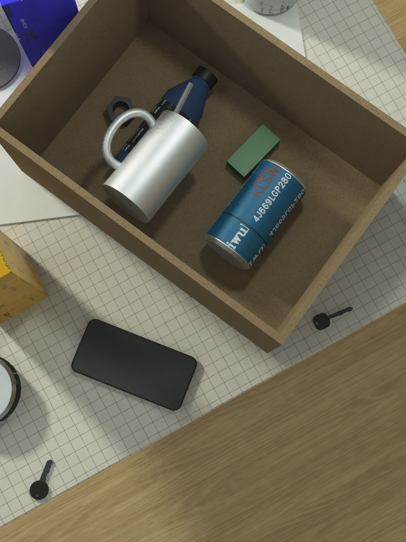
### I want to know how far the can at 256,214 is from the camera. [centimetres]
About 90.9 centimetres.

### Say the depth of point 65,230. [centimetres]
Somewhere near 97.7 centimetres.

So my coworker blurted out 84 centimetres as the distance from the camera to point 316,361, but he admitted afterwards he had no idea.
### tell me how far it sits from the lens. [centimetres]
Looks like 156.1 centimetres.

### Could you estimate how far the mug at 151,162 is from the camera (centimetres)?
The mug at 151,162 sits about 86.6 centimetres away.

